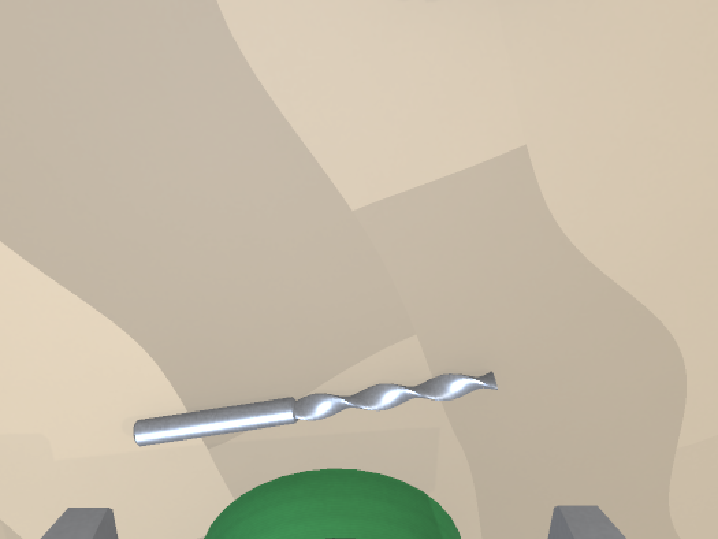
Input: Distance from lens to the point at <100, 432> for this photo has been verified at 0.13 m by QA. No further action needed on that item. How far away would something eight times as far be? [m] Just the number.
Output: 1.04
